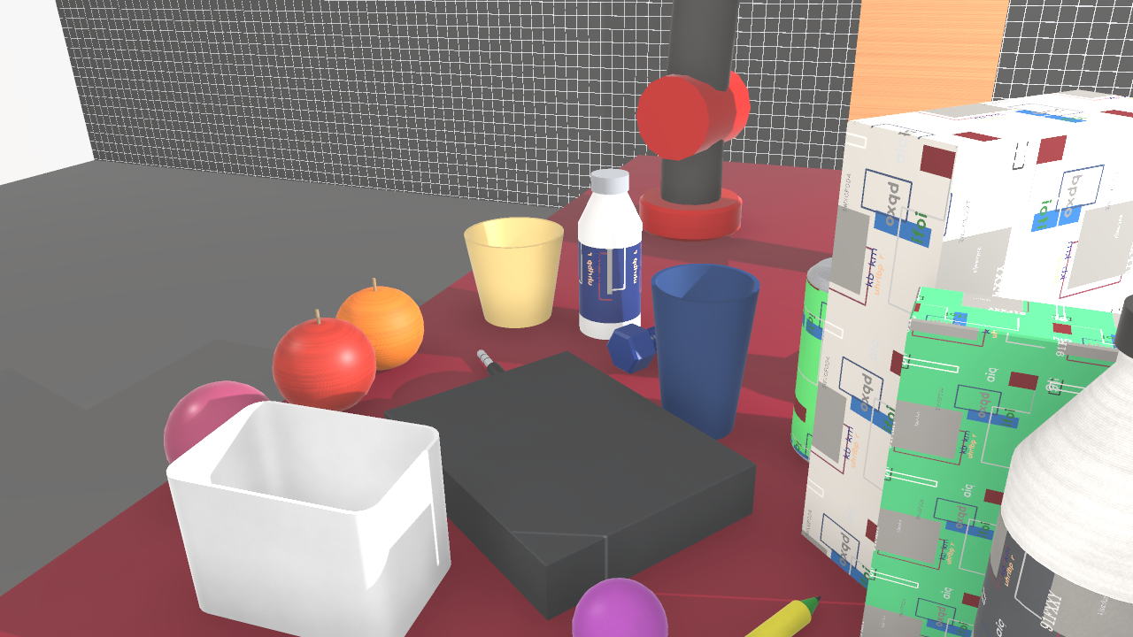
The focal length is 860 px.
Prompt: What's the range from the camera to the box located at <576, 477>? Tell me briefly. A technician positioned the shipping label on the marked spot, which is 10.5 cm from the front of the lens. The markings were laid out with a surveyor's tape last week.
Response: The box located at <576, 477> is at a depth of 46.9 cm.

